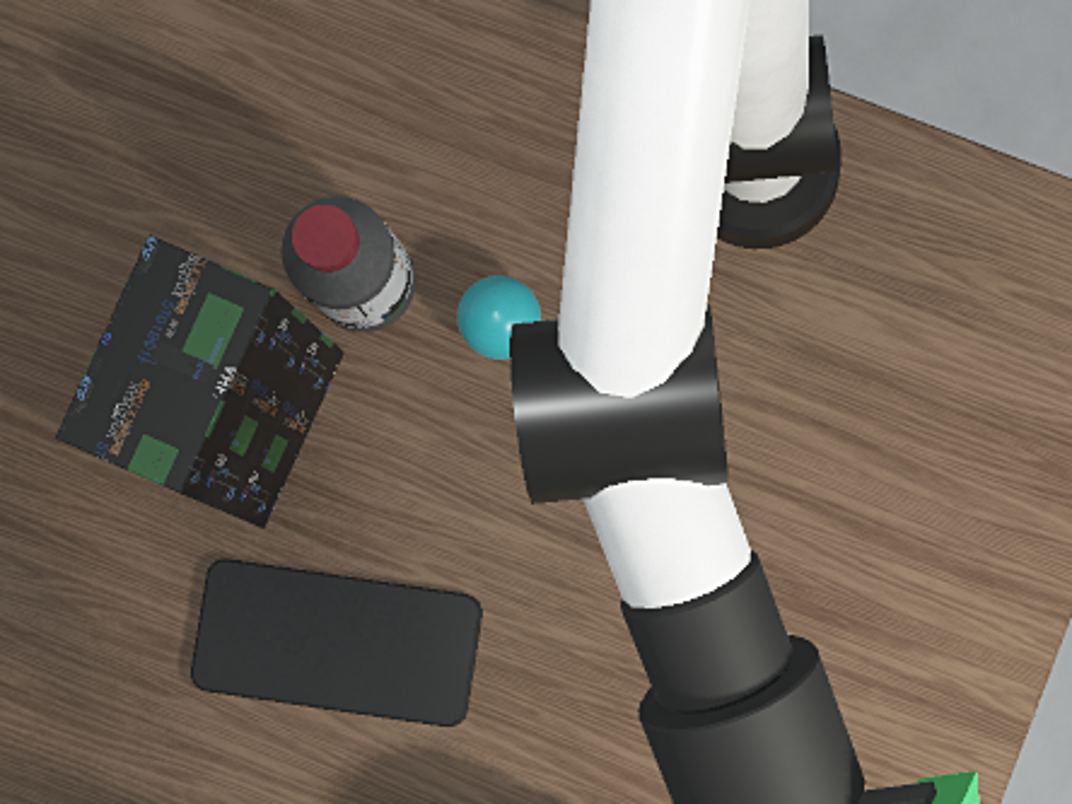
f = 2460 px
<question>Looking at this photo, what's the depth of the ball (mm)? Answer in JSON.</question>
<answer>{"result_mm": 1236}</answer>
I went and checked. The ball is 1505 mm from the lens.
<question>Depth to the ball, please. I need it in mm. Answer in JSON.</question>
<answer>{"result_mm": 1505}</answer>
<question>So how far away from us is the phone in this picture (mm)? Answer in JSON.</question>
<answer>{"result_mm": 1534}</answer>
